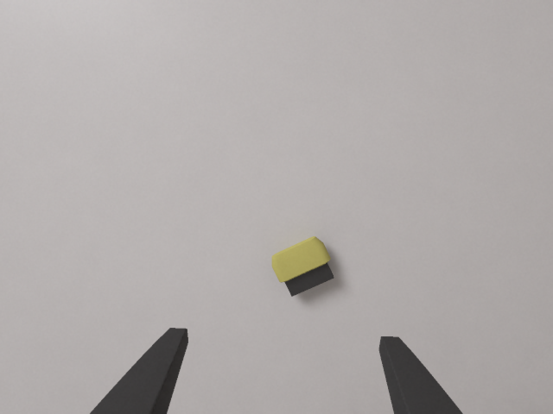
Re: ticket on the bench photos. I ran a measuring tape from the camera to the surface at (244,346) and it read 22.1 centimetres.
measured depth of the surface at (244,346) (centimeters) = 22.1
